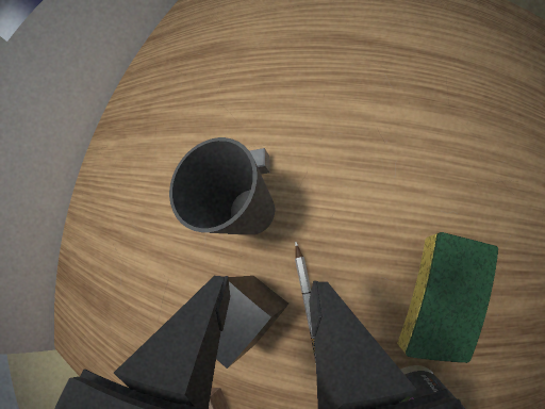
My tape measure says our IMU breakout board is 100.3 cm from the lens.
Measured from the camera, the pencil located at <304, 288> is 21.7 cm away.
